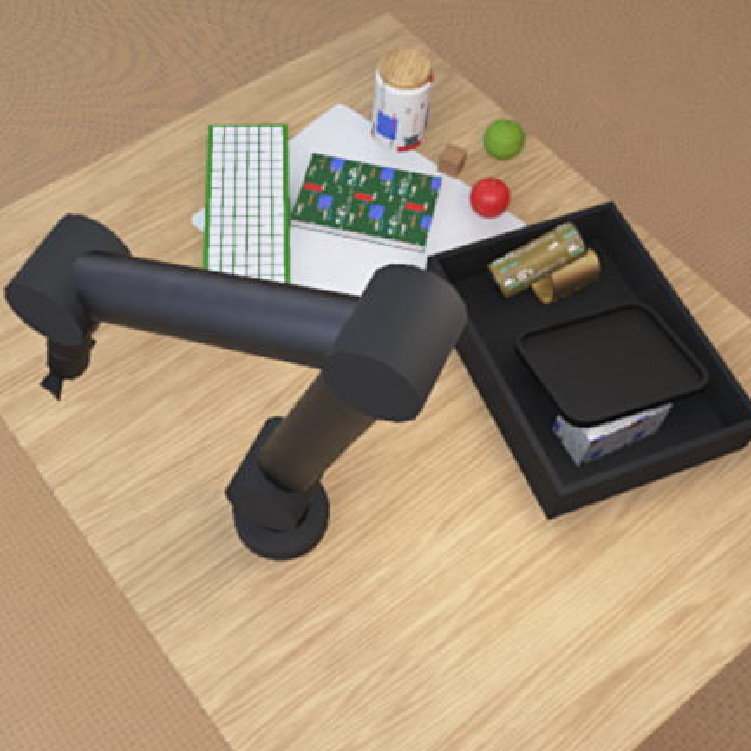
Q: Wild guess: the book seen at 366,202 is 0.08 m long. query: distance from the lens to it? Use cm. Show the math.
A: Real span ≈ 20.7 cm
Edge pixels: (301, 189), (432, 215)
Apparent span = √((432 - 301)² + (215 - 189)²) = 134 px
Focal length ≈ 1020 px
Distance from the camera = focal length · real span / apparent span = 1020 · 20.7 / 134 = 157.6 cm
